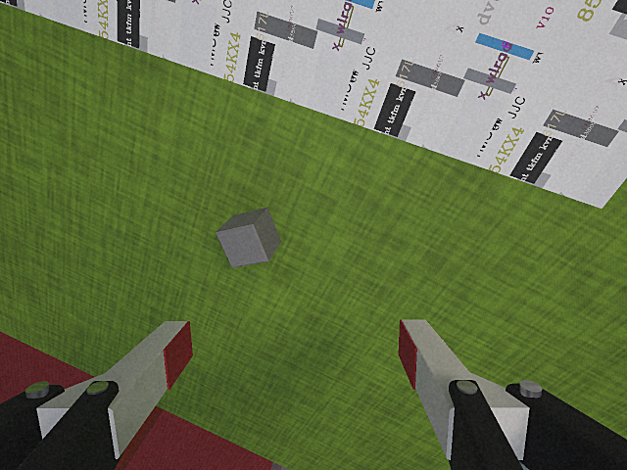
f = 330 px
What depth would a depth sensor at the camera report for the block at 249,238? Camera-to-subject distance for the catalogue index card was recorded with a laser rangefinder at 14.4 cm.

about 14.6 cm

